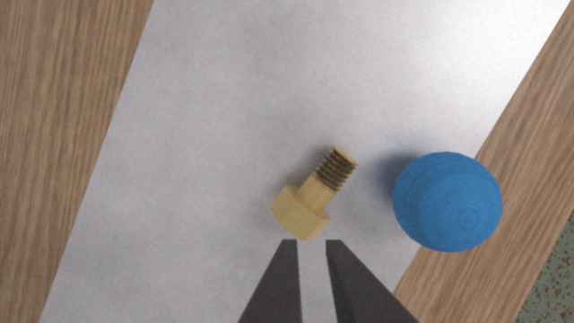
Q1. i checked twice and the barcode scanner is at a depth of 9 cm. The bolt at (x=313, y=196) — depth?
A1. 20.3 cm

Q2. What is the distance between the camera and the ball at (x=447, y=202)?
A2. 17.2 cm

